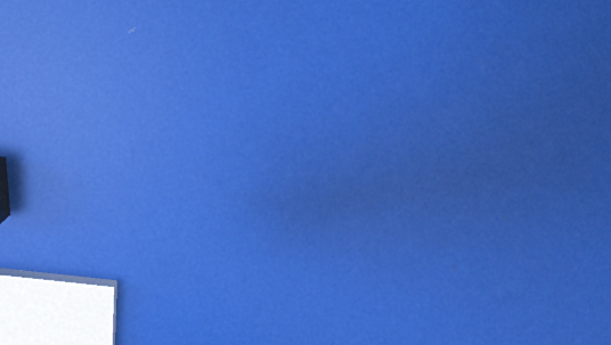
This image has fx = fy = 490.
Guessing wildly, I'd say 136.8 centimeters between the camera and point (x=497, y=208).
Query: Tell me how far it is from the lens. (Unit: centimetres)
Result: Approximately 21.5 centimeters.
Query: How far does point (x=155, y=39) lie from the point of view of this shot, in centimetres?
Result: Somewhere near 17.6 centimeters.
